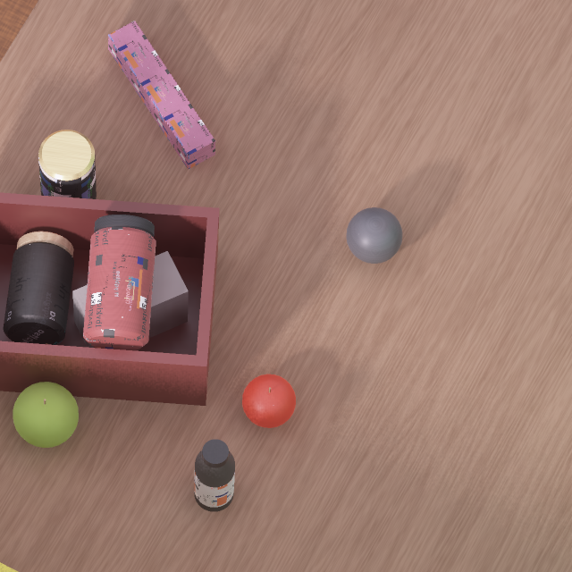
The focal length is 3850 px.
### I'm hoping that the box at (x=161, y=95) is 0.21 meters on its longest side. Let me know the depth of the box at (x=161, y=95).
4.62 meters.

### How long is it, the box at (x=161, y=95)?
0.2 meters.

